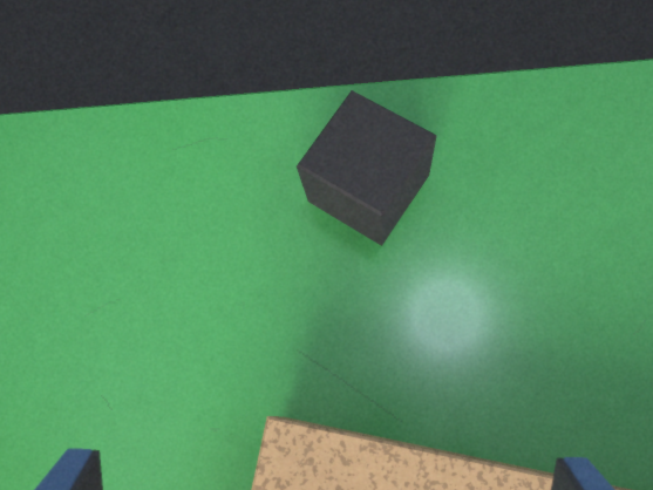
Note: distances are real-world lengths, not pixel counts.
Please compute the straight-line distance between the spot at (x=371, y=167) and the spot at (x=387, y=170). around 0.2 in
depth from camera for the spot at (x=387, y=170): around 6.9 in
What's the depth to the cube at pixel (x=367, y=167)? around 6.9 in
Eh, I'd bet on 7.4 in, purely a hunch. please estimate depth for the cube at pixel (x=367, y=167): around 6.9 in
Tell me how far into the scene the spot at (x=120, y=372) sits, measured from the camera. around 7.7 in
